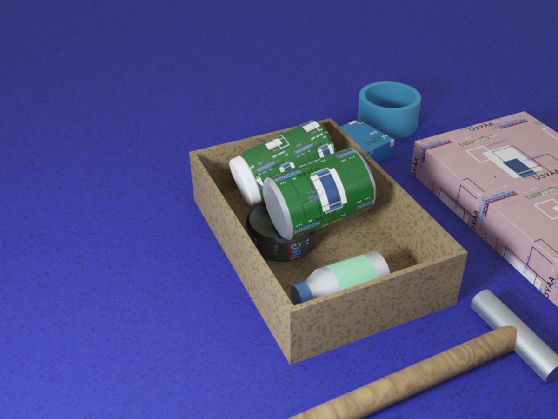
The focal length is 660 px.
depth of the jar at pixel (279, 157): 79 cm.
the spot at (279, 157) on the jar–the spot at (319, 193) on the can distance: 10 cm.
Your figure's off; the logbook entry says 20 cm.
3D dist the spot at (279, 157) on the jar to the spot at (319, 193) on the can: 20 cm.
